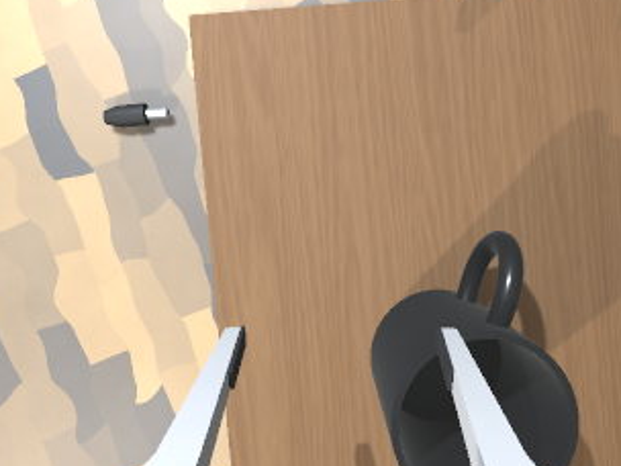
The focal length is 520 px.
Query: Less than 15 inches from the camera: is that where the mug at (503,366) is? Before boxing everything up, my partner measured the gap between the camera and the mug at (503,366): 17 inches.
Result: No
